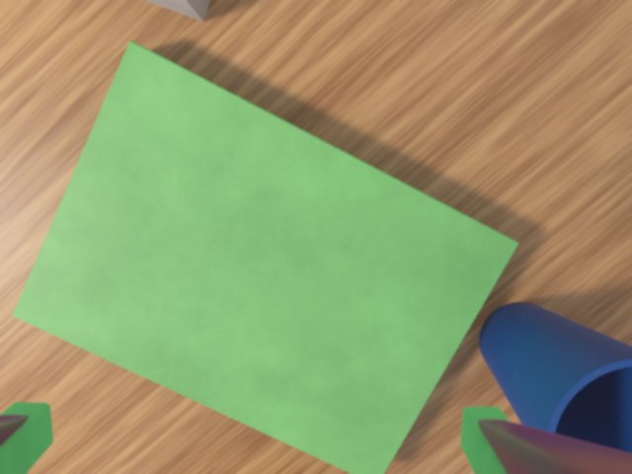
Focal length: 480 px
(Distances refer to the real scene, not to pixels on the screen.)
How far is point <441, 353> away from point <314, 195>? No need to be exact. 11 centimeters
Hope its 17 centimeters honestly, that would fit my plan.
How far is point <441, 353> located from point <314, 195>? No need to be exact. 11 centimeters
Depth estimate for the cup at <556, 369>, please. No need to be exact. 20 centimeters
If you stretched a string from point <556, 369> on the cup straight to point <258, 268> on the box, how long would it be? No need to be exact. 15 centimeters
